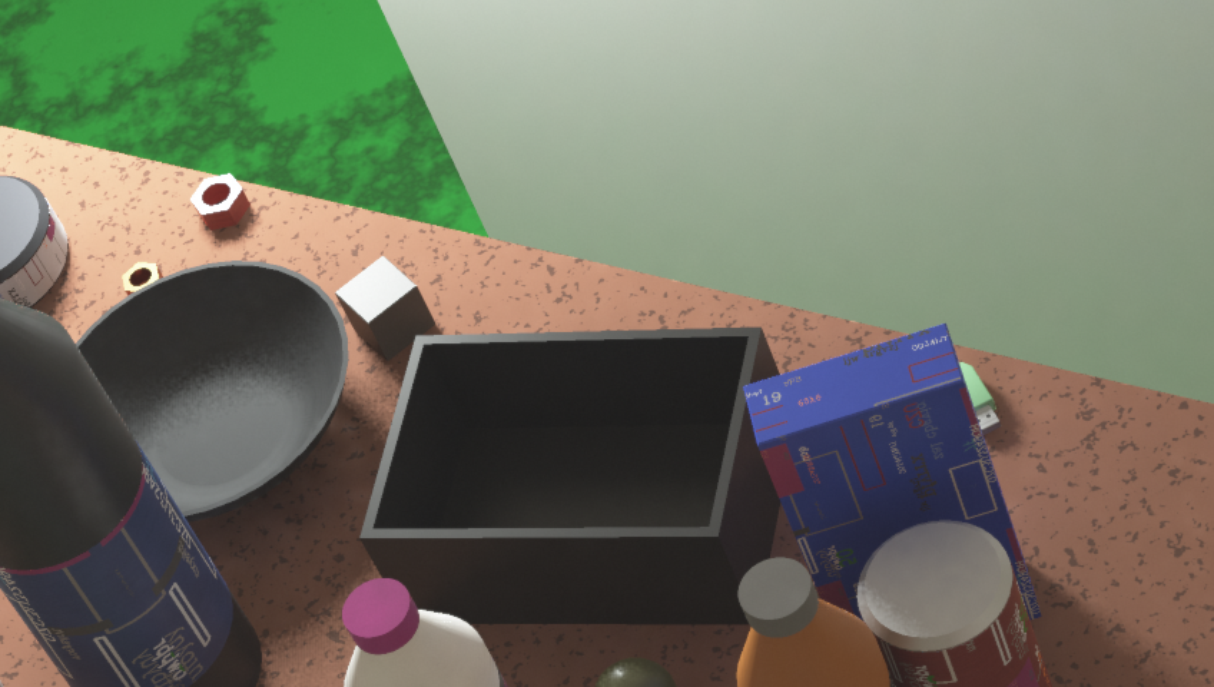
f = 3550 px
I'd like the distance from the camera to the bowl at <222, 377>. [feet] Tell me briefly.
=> Estimated at 6 feet.
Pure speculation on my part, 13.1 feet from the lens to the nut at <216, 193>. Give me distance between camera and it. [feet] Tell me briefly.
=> The depth is 6.3 feet.
